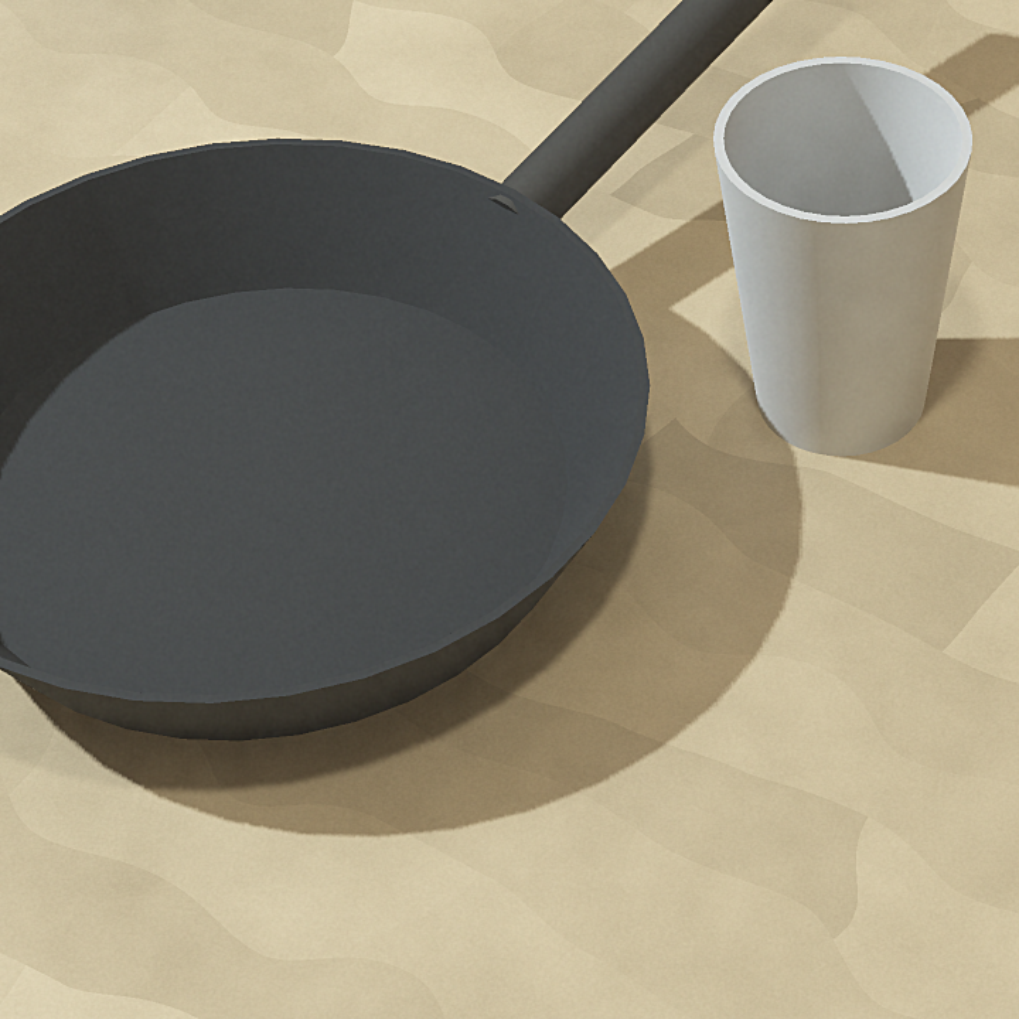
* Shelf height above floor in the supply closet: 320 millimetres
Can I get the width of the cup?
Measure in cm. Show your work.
Depth ~ 96.0 cm
Edge pixels: (737, 273), (954, 236)
Apparent size = sqrt((954 - 737)**2 + (273 - 236)**2) = 220 px
Focal length ~ 3220 px
Actual size = depth * apparent size / focal length = 96.0 * 220 / 3220 = 6.6 cm
